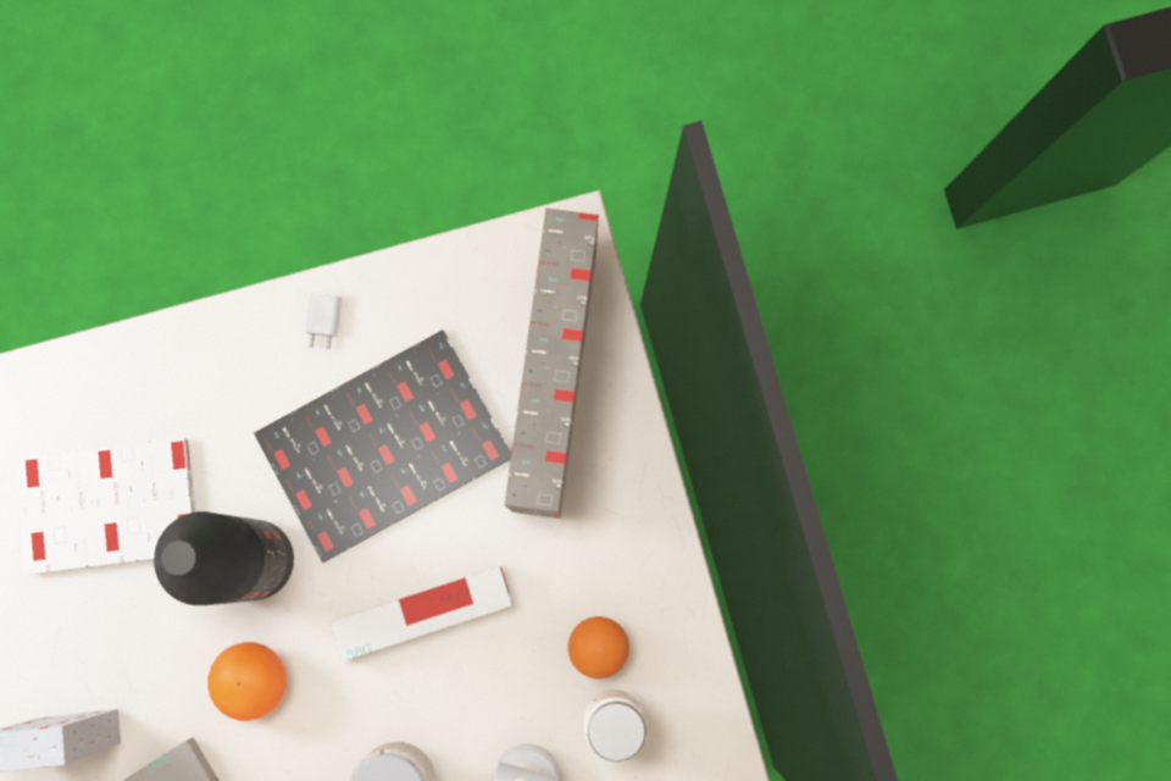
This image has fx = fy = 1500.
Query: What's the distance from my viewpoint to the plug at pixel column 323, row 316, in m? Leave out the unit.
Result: 1.64
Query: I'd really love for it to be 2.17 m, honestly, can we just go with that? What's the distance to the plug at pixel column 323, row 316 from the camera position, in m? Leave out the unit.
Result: 1.64
